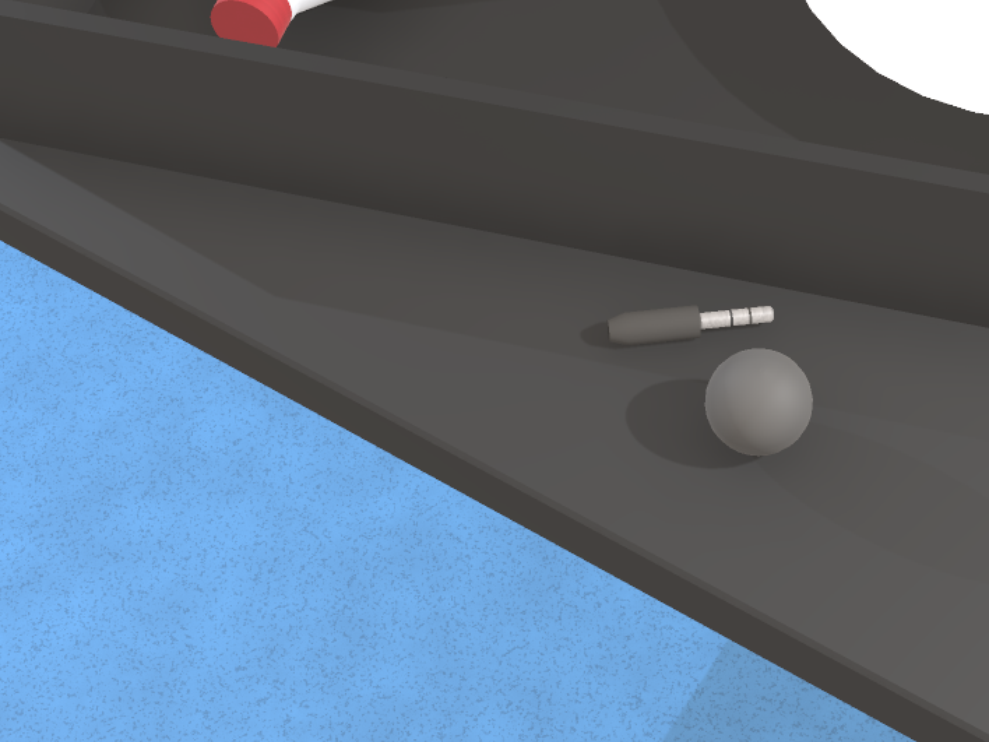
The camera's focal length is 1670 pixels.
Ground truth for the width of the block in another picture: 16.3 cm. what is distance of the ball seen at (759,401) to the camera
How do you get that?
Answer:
Physical size: about 3.9 cm
Edges: (706, 401), (812, 401)
Size in the image = 812 - 706 = 106 px
Distance = focal length * physical size / size in the image = 1670 * 3.9 / 106 = 61.4 cm
